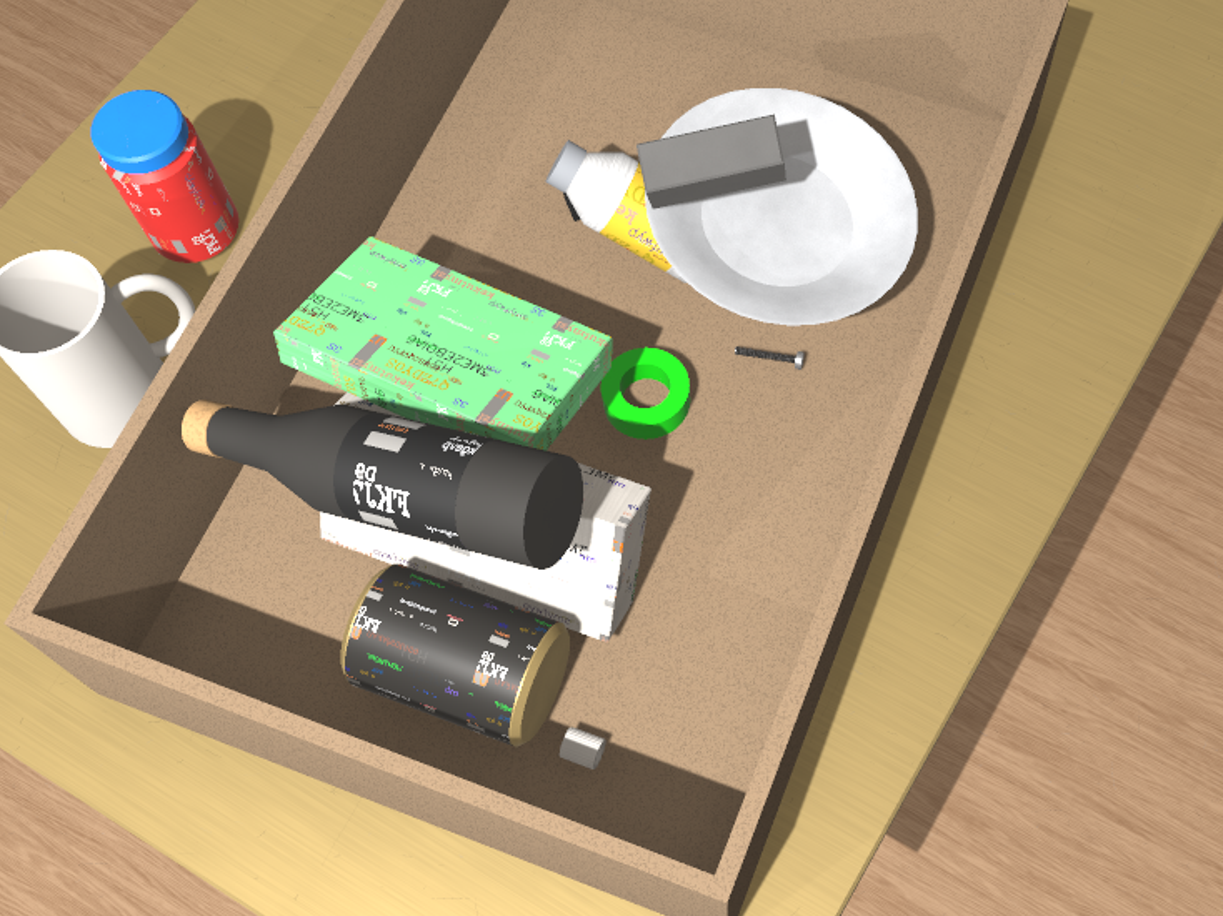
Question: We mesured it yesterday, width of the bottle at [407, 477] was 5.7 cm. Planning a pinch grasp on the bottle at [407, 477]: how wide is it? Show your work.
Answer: Physical span ≈ 5.7 cm (given)
Answer: 5.7 cm
